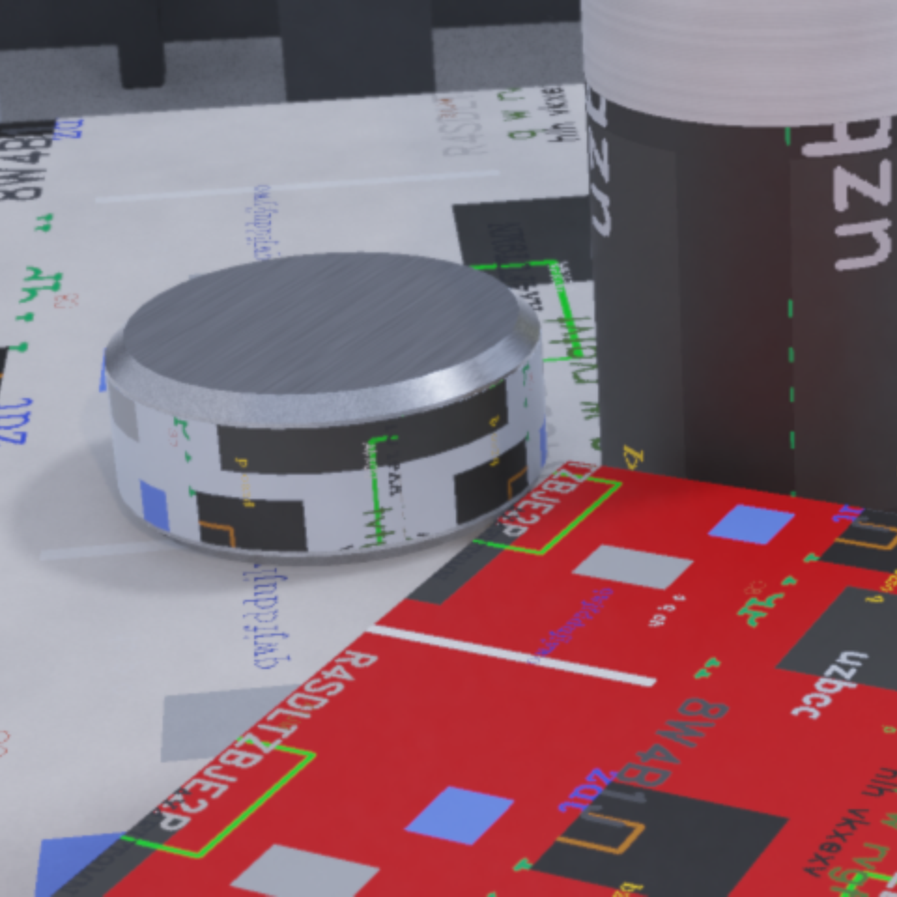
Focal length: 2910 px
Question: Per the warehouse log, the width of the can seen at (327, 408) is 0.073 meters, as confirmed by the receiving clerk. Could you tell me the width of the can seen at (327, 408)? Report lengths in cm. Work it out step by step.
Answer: True span = 7.3 cm, as given
There's nothing to calculate: the width is 7.3 cm.
